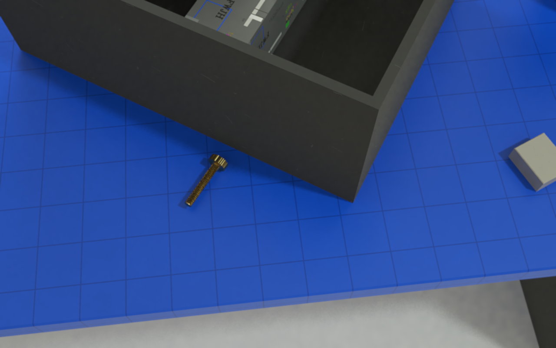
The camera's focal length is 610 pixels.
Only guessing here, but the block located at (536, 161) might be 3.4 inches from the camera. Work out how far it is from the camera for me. Approx. 23.3 inches.
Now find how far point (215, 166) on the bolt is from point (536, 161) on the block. Approx. 12.3 inches.
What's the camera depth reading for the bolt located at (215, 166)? Approx. 23.5 inches.
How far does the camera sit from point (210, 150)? Approx. 24.3 inches.
